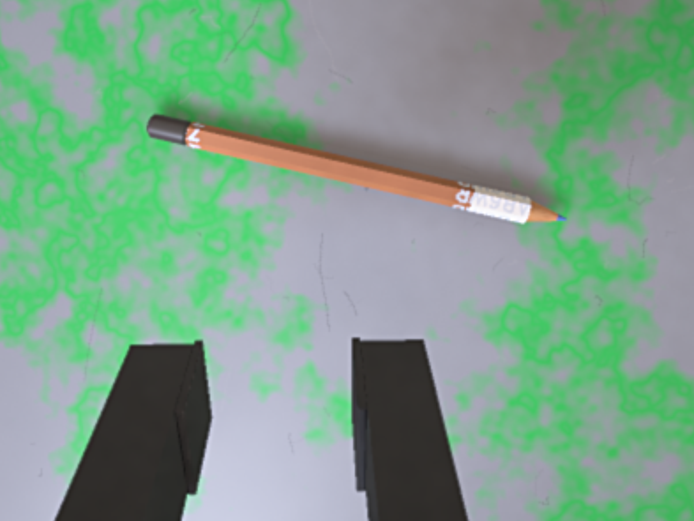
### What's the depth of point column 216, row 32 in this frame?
Approx. 18.3 cm.

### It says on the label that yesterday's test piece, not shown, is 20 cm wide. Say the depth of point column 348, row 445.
Approx. 20.5 cm.

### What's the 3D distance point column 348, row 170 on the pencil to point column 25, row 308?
Approx. 12 cm.

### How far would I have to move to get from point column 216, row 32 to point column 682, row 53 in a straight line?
Approx. 14 cm.

